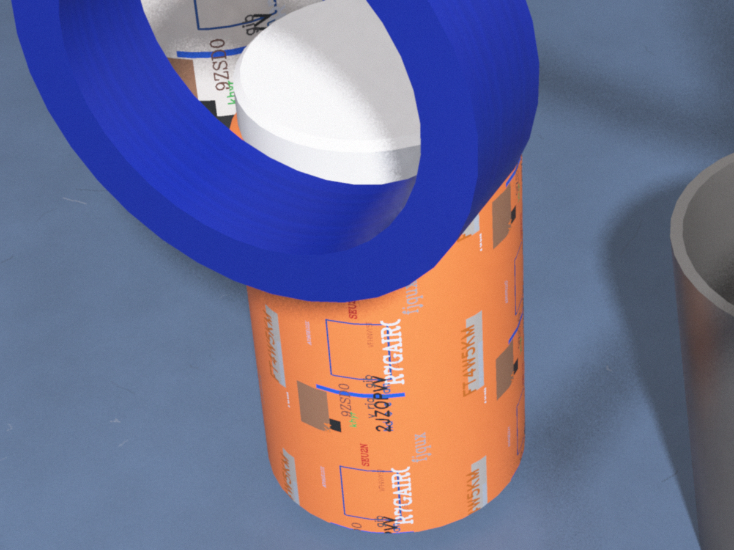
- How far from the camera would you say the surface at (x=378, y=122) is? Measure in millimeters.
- 482 millimeters
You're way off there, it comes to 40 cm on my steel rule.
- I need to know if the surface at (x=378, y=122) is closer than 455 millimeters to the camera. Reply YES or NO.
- YES
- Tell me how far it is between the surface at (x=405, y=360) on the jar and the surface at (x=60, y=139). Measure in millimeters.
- 206 millimeters
